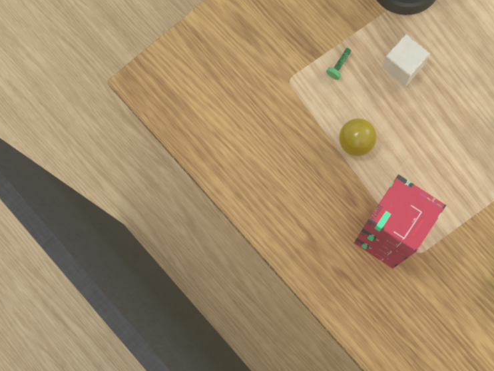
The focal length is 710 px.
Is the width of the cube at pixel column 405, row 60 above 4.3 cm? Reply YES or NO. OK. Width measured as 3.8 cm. NO
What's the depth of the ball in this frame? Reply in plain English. Relative to the camera, the ball sits at a depth of 77 cm.
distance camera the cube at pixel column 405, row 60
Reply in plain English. The camera sees the cube at pixel column 405, row 60 at a depth of 78.9 cm.
